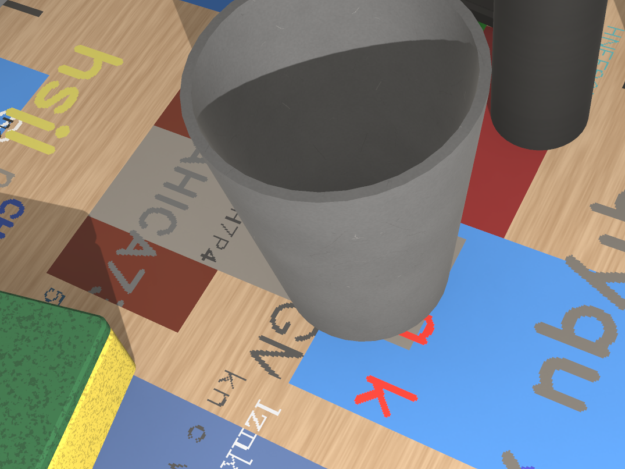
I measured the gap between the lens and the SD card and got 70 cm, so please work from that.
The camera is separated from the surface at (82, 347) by 29 cm.
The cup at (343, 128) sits 32 cm from the camera.
